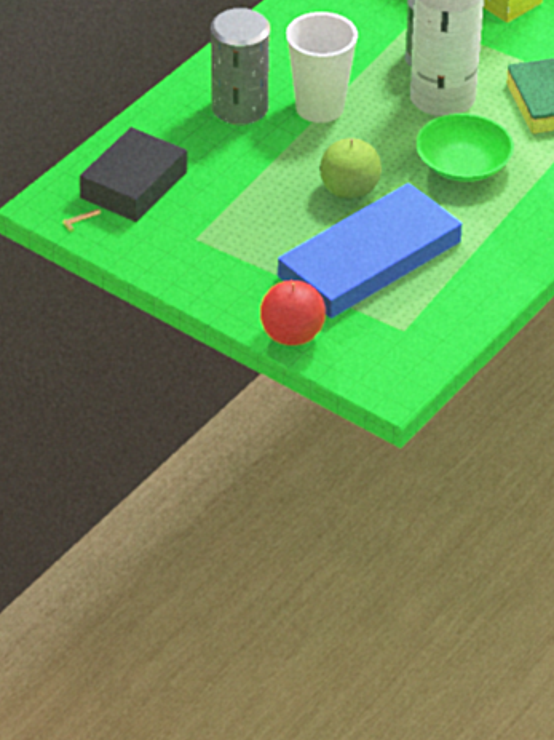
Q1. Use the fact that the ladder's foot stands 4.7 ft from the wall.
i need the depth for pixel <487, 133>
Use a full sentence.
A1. Measured from the camera, pixel <487, 133> is 10.8 ft away.

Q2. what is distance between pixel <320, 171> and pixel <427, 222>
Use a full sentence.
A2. The segment joining pixel <320, 171> and pixel <427, 222> has a length of 0.5 ft.

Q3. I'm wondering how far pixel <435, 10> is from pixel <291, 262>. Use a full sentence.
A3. The direct distance between pixel <291, 262> and pixel <435, 10> works out to 1.1 ft.

